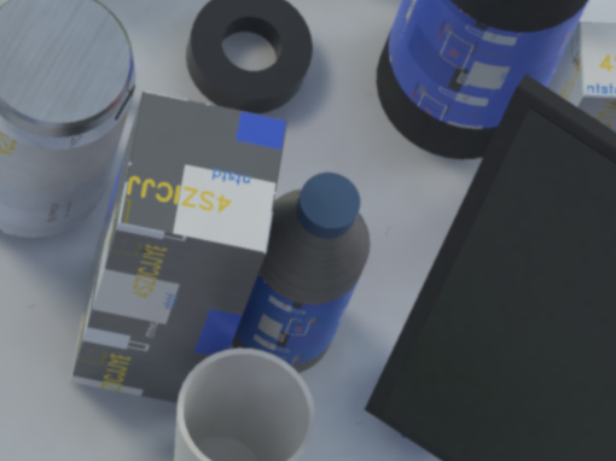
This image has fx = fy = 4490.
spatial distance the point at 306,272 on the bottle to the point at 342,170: 0.17 meters
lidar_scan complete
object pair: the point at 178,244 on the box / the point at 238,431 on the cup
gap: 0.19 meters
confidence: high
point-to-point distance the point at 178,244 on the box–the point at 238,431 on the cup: 0.19 meters
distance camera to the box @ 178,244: 2.11 meters
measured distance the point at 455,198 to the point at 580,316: 0.36 meters
